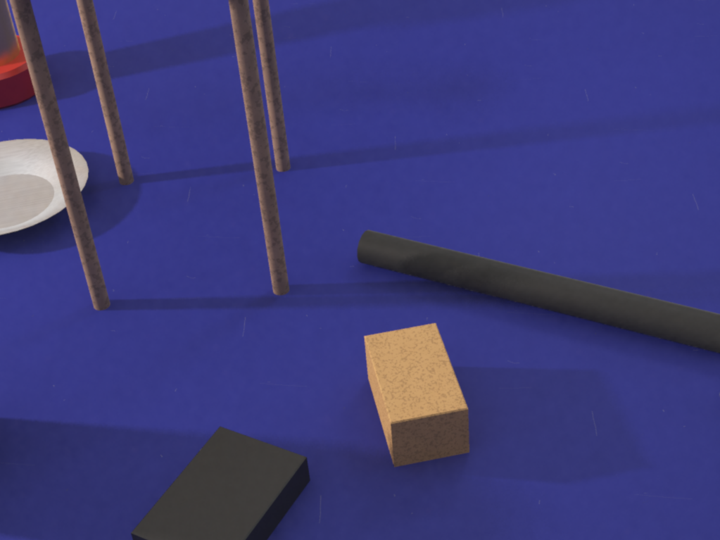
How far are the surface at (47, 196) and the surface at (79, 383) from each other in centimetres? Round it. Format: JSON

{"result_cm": 23}

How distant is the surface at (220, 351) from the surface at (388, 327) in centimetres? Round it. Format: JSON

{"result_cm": 12}

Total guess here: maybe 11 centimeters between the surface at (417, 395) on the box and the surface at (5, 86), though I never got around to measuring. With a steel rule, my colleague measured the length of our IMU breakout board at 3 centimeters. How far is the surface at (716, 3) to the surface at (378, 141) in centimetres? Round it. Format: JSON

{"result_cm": 39}

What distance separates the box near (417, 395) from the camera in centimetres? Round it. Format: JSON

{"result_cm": 73}

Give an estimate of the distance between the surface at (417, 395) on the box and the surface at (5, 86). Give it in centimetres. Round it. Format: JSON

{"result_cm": 57}

